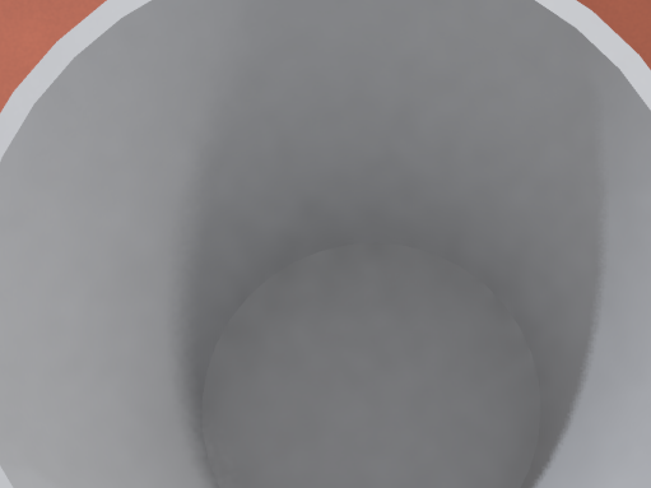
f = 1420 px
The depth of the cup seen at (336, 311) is 9.7 inches.
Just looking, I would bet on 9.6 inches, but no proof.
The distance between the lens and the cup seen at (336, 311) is 9.7 inches.
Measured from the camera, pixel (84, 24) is 6.9 inches away.
